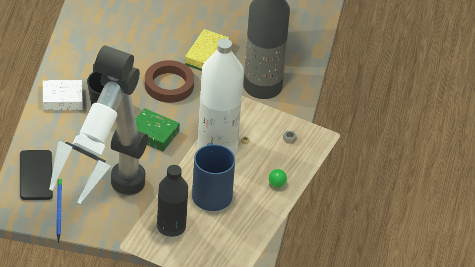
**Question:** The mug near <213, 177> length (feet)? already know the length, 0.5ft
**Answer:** 0.5ft.

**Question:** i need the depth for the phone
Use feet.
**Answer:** It's 18.5ft away.

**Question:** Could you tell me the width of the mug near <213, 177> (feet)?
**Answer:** 0.3ft wide.

